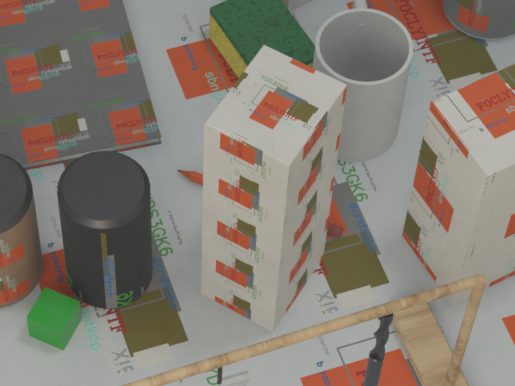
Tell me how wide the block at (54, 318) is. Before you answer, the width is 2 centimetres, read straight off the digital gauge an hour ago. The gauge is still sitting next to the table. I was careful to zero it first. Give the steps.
Physical size: about 2.0 cm (your figure)
No estimate is needed, so the answer is 2.0 cm.
